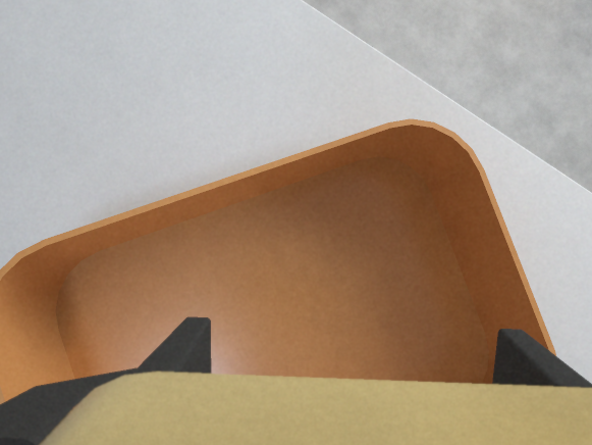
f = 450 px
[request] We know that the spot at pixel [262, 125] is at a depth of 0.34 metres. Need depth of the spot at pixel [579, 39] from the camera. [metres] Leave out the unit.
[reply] 1.316
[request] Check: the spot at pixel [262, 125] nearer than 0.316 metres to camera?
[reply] No.
